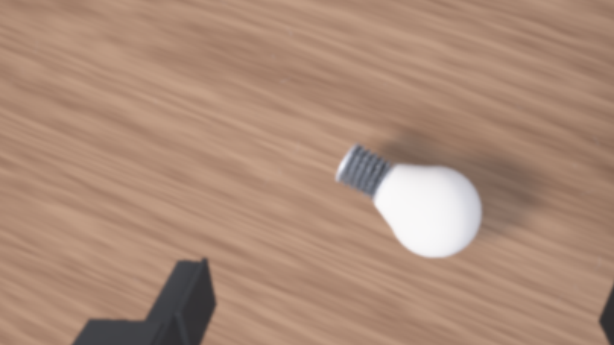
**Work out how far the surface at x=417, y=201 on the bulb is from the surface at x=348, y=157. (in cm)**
4.4 cm

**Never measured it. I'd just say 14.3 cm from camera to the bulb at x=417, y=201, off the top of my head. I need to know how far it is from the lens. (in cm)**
23.3 cm

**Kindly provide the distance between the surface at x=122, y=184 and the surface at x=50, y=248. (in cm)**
7.2 cm

